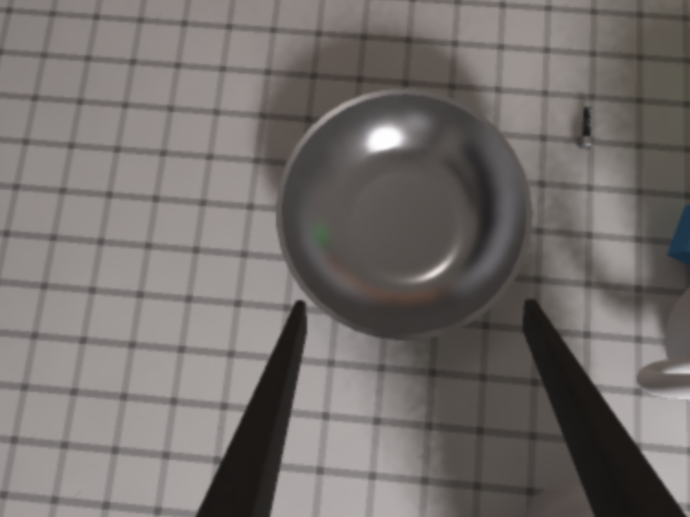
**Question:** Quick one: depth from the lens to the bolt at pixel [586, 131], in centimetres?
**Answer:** 31.3 cm.

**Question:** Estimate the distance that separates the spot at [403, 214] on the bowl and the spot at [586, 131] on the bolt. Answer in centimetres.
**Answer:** 11.2 cm.

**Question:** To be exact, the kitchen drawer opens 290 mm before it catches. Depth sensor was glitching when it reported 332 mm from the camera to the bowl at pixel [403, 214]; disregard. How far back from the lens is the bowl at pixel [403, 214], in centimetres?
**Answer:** 31.8 cm.

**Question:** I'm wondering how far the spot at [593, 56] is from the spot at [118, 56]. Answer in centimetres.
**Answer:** 28 cm.

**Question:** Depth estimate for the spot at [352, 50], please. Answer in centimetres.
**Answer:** 33.5 cm.

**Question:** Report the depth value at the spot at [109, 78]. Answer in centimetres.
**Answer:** 34.3 cm.

